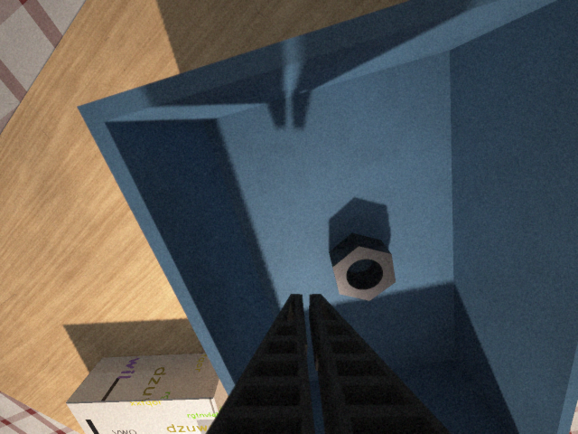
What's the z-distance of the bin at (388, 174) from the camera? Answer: about 15.6cm
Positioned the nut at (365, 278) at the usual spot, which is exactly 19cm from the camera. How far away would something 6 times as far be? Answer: 114cm
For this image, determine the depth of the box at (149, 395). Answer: about 20.6cm
